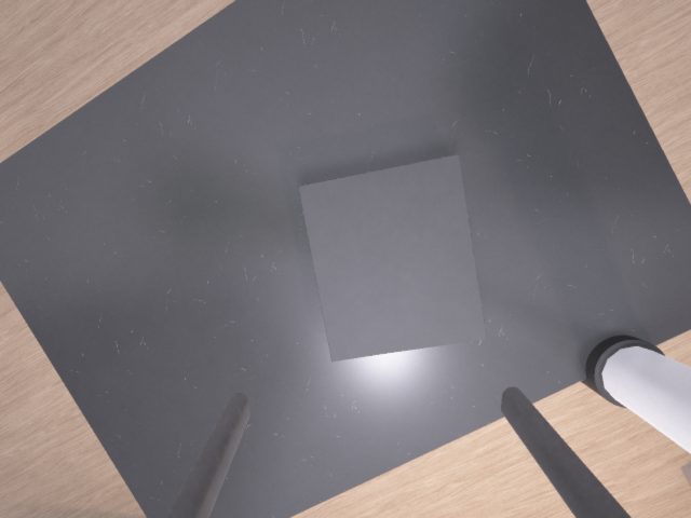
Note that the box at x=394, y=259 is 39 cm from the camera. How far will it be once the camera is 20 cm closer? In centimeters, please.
19 cm.
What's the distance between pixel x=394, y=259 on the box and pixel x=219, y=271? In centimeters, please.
24.2 cm.
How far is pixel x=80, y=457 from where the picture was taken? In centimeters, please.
154.6 cm.
